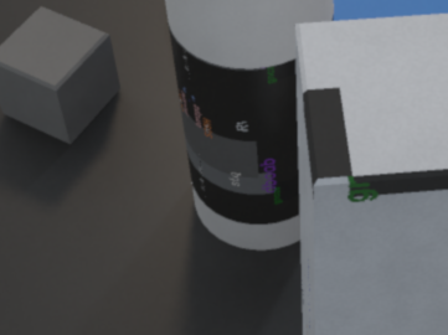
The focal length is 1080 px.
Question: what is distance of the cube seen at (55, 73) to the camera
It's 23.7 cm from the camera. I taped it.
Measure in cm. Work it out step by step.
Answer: Depth = 23.7 cm (as stated)
Answer: 23.7 cm
